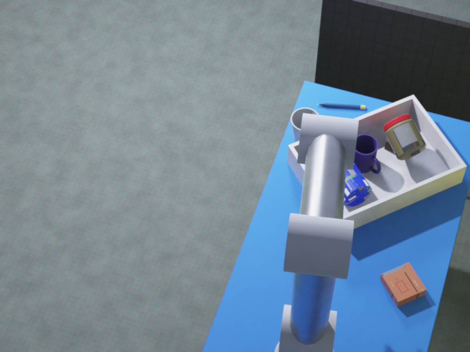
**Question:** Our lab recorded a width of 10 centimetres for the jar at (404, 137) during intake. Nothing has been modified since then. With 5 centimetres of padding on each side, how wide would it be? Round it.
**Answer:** 20 centimetres

